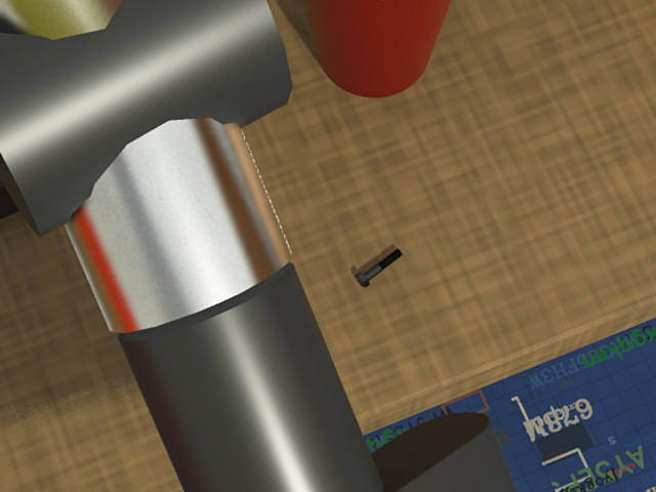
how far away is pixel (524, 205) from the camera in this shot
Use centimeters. 69.9
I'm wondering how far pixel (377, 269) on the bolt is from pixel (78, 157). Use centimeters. 29.9
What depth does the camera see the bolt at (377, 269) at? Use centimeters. 68.2
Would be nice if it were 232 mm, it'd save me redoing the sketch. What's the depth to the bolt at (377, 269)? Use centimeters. 68.2
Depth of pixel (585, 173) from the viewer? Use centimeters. 70.5
